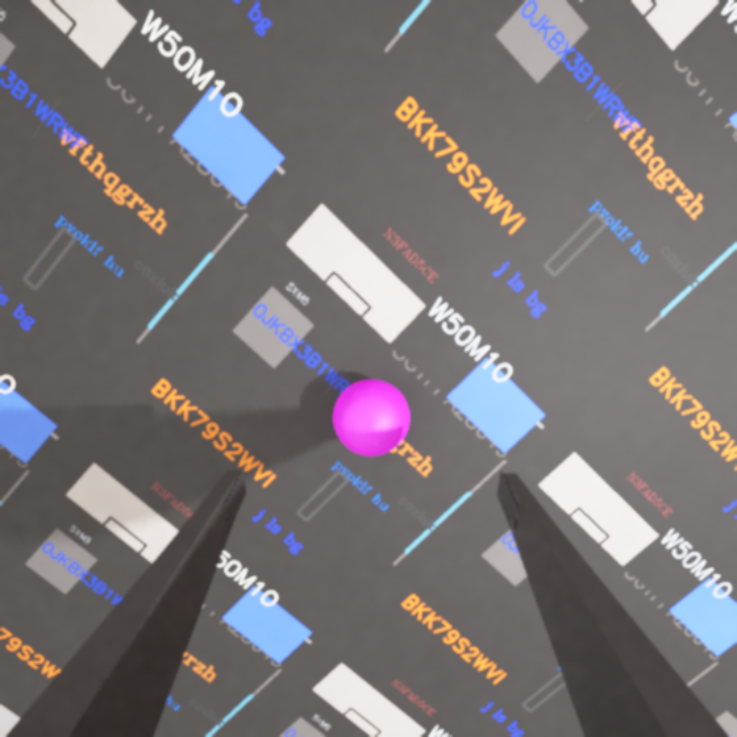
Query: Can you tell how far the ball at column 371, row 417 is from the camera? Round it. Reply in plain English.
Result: I'd estimate 20 cm.
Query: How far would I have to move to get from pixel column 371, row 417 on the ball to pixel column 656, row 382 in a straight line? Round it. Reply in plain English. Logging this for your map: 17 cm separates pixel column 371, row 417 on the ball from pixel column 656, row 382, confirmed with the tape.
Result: That's given as 17 cm.
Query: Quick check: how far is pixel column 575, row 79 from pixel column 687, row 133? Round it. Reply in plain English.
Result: It comes to 7 cm.
